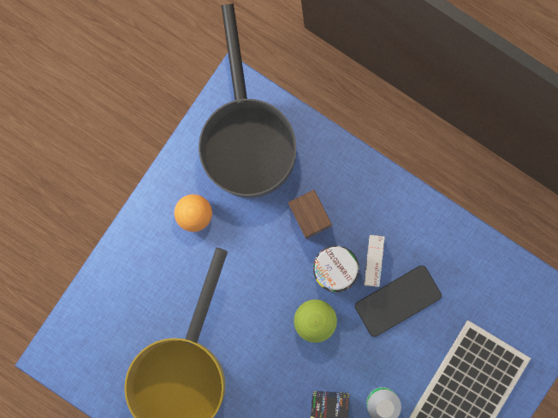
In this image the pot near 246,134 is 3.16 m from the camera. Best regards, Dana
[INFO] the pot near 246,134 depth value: 3.16 m
